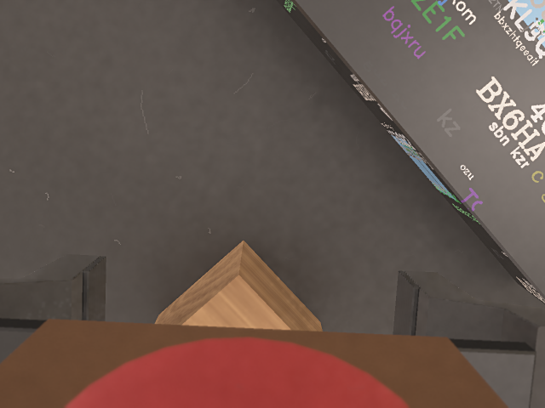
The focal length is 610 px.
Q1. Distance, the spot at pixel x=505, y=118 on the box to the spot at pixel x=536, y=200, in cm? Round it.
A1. 3

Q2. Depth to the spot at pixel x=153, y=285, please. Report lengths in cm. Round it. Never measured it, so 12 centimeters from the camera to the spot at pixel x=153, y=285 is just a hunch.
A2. 21

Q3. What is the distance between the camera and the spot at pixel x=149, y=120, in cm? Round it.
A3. 20

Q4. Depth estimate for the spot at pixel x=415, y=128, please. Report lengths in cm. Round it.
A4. 18

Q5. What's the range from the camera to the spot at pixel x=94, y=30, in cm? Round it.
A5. 20

